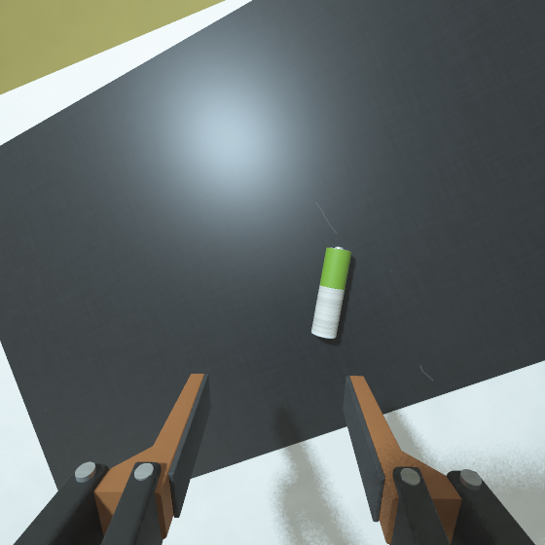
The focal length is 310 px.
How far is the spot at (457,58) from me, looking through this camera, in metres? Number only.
0.17

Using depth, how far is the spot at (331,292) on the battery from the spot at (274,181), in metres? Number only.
0.08

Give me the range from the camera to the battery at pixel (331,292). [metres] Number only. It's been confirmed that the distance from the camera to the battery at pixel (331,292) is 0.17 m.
0.17

